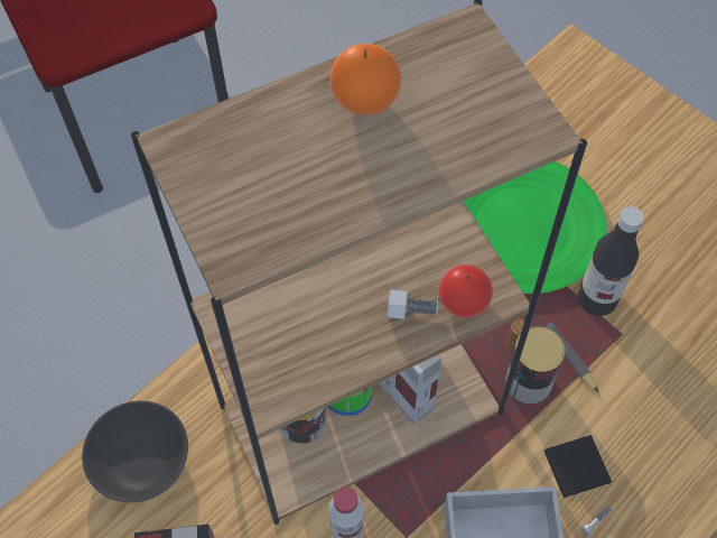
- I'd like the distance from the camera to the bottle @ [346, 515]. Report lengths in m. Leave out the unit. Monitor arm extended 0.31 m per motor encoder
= 1.29
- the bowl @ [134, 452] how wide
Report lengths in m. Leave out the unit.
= 0.14
